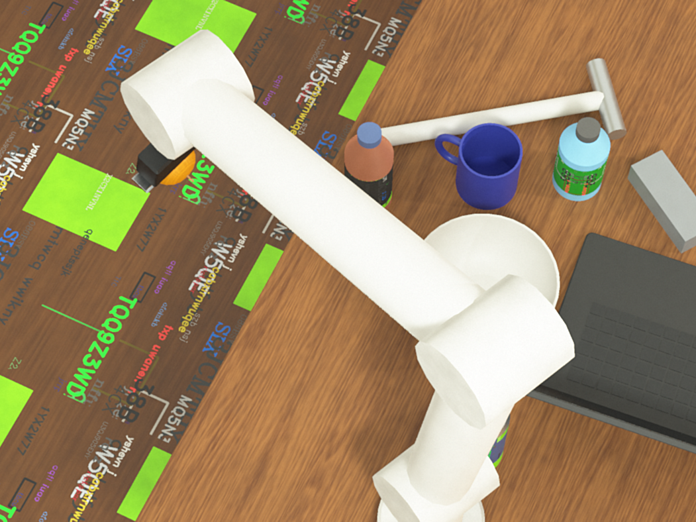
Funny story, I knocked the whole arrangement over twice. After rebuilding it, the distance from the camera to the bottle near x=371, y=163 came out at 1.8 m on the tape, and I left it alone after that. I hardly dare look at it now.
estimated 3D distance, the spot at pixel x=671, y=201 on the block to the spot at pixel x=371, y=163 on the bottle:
0.3 m.
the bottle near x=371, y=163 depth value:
1.8 m.
